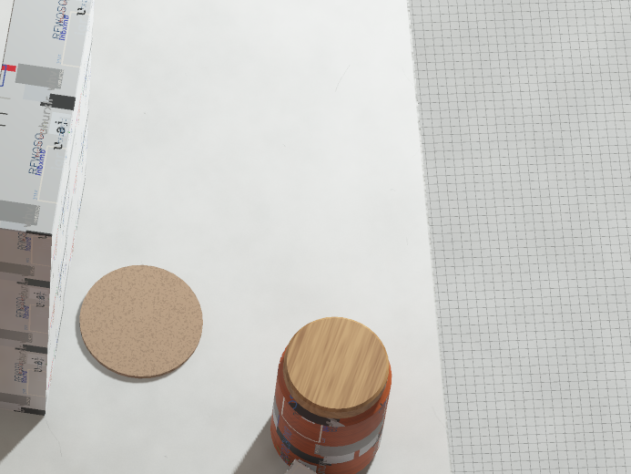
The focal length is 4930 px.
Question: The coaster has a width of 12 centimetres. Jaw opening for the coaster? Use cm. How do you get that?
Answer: Actual span: about 12.0 cm (given)
There's nothing to calculate: the width is 12.0 cm.
